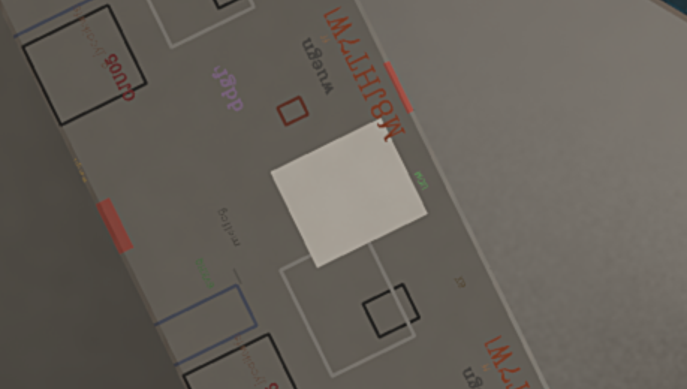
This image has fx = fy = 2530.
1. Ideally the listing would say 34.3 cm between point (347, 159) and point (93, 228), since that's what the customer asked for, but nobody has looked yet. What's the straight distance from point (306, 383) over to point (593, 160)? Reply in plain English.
Close to 32 cm.
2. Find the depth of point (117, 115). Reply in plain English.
About 40.6 cm.
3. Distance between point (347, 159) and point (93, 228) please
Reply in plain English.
It comes to 31 cm.
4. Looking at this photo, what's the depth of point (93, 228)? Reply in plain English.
Roughly 70.9 cm from the viewpoint.
